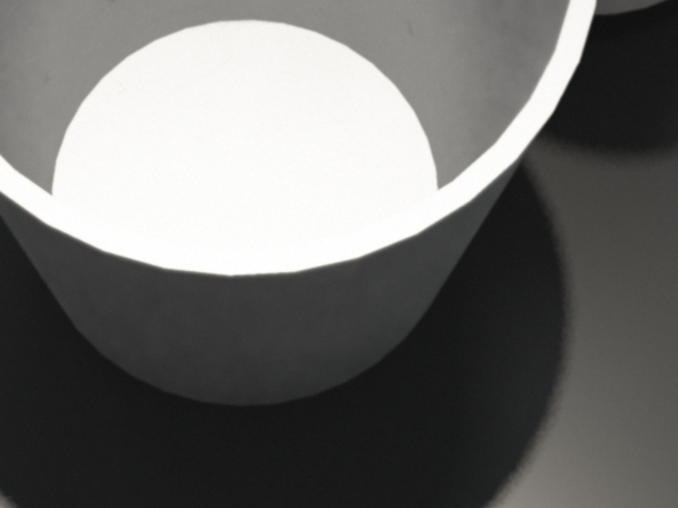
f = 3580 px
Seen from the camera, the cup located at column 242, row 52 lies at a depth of 531 mm.
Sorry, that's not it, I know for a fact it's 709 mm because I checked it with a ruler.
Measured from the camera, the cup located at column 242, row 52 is 709 mm away.
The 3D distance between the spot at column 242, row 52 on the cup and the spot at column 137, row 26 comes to 22 mm.
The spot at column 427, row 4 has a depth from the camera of 677 mm.
